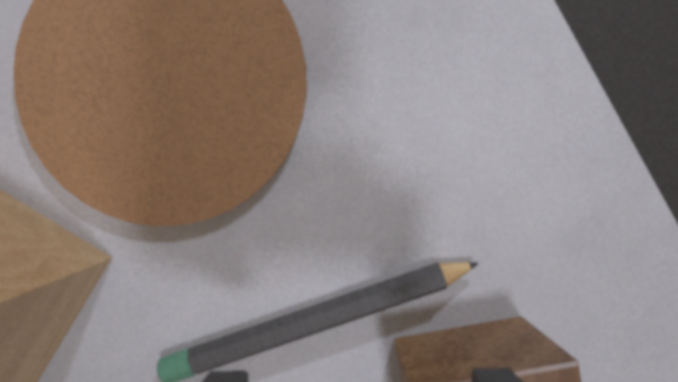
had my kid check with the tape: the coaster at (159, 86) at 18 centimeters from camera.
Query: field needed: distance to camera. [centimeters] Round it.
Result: The distance from the camera to the coaster at (159, 86) is 18 centimeters.
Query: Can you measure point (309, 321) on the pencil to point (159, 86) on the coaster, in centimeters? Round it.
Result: In the real scene, point (309, 321) on the pencil and point (159, 86) on the coaster are separated by 9 centimeters, point to point.
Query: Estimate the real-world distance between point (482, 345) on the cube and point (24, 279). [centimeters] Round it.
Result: The straight-line distance between point (482, 345) on the cube and point (24, 279) is 13 centimeters.
